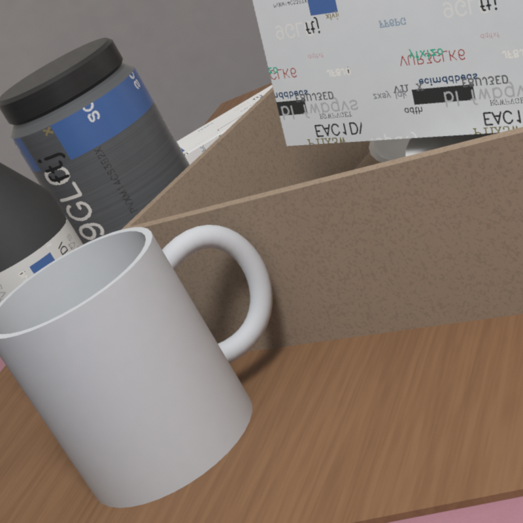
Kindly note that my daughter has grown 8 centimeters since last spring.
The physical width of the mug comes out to 11 centimeters.
